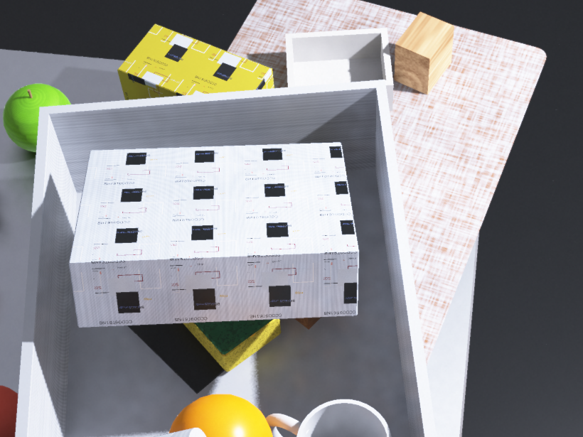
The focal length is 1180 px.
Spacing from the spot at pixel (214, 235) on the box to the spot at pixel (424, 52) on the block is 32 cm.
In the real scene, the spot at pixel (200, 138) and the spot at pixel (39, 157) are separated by 13.3 cm, point to point.
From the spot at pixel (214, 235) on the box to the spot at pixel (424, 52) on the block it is 32 cm.
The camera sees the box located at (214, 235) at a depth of 79 cm.
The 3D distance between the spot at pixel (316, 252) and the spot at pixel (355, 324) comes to 16.3 cm.
